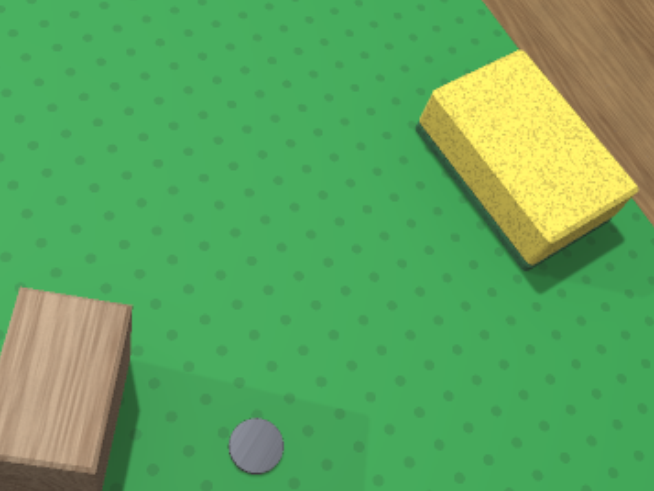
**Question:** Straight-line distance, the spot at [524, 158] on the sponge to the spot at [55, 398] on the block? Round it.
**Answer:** 22 centimeters

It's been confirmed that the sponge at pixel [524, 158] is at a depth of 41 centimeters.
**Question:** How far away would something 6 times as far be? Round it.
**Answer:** 246 centimeters

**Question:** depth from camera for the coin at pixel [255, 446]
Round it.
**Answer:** 36 centimeters

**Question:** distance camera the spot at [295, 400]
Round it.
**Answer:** 38 centimeters

